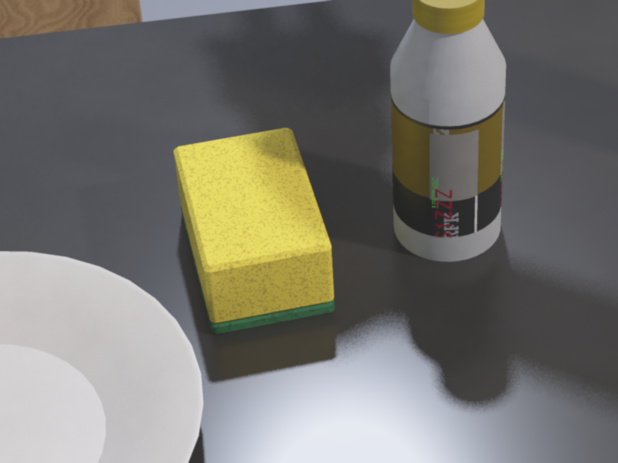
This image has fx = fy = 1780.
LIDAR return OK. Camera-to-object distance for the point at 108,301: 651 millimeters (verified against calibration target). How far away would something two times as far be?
1302 millimeters
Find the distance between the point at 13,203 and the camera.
715 millimeters
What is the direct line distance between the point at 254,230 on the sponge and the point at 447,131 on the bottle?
79 millimeters
